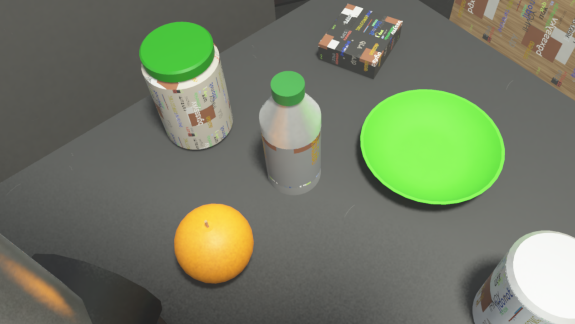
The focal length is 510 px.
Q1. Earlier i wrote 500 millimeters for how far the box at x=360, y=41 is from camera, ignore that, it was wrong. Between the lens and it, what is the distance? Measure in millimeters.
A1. 637 mm.

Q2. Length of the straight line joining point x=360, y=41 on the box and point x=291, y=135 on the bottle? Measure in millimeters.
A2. 229 mm.

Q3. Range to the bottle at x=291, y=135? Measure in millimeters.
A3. 467 mm.

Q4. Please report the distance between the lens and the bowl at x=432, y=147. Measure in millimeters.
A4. 574 mm.

